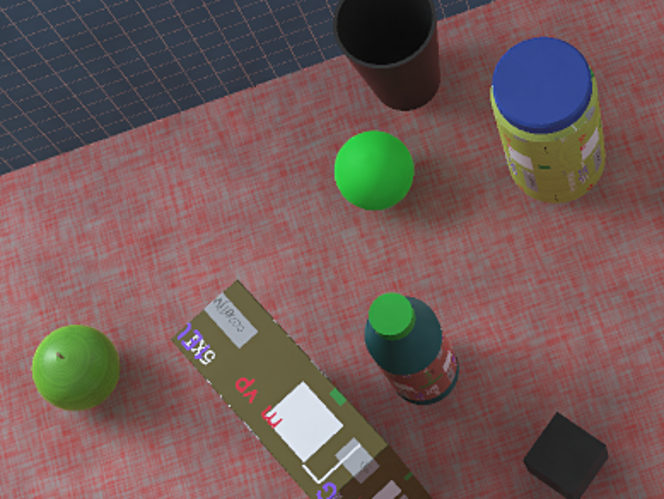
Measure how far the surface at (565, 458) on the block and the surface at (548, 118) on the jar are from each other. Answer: Around 24 cm, point to point.
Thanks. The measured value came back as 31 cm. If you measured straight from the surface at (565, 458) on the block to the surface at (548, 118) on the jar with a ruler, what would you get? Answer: I get 31 cm.
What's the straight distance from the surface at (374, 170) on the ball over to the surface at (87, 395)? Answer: It comes to 35 cm.
